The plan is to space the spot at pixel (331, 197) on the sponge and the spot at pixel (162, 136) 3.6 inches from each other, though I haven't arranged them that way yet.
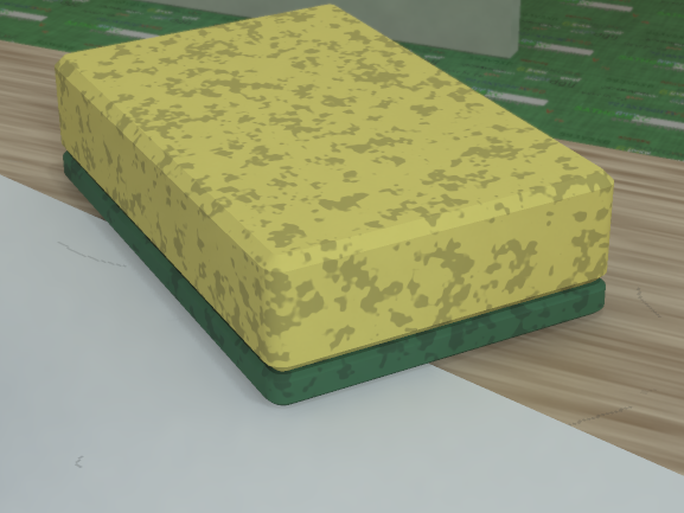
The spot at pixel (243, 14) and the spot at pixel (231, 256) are 78.2 inches apart.
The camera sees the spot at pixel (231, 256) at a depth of 10.2 inches.
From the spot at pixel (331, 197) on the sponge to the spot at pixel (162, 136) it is 1.6 inches.
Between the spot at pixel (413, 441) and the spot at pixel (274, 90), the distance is 3.4 inches.
